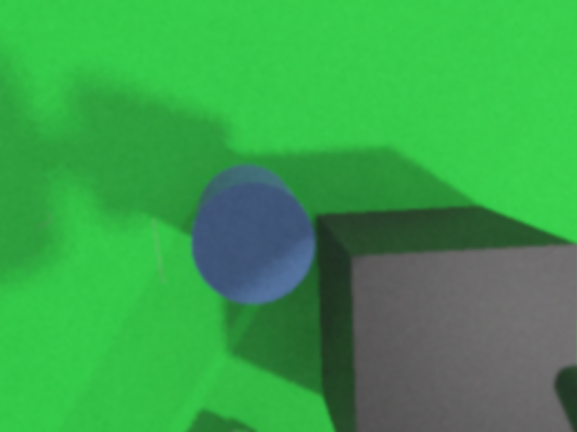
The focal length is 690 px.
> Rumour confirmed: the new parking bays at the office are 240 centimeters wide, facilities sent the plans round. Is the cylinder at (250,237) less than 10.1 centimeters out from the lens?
No
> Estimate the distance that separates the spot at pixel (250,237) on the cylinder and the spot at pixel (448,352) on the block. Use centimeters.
4.3 centimeters
